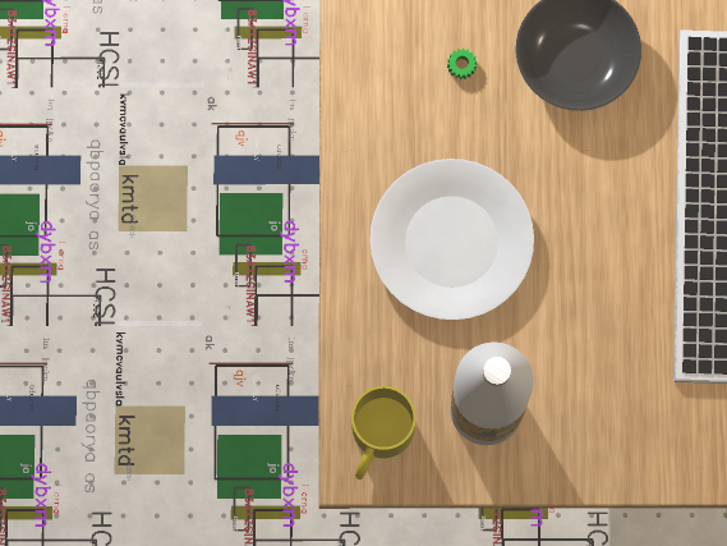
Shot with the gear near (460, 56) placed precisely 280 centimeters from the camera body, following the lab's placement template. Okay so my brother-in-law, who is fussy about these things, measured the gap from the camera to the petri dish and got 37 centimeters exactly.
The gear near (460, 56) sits 280 centimeters from the camera.
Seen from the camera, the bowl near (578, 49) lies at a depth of 281 centimeters.
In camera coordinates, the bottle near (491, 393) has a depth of 253 centimeters.
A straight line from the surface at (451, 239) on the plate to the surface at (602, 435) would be 24 centimeters long.
